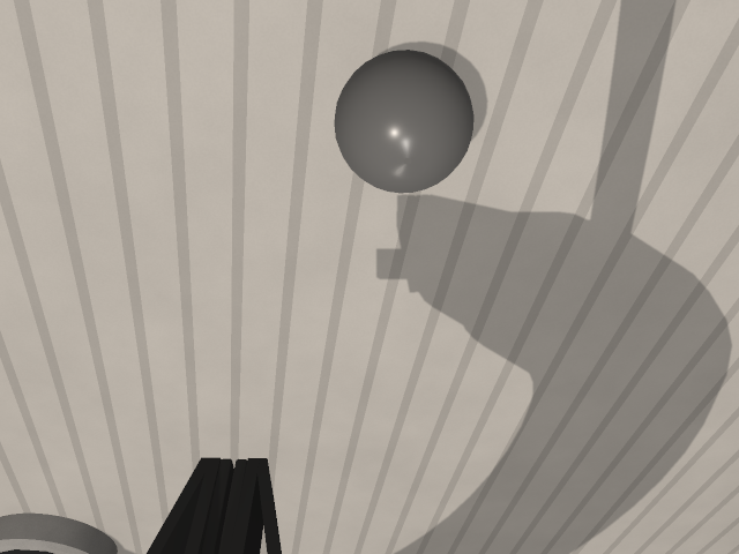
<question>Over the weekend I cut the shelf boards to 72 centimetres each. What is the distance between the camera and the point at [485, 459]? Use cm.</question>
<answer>37.1</answer>
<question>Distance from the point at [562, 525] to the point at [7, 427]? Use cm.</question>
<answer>34.8</answer>
